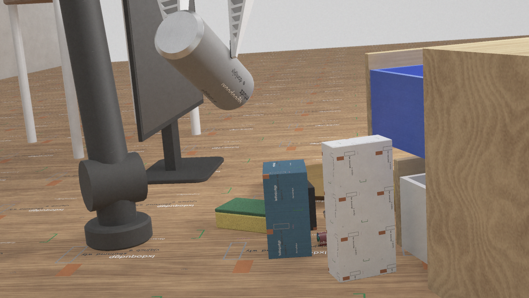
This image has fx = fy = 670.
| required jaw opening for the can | 5 cm. |
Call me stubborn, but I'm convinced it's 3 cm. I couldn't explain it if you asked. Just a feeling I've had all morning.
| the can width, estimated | 5 cm. |
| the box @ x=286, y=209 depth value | 98 cm. |
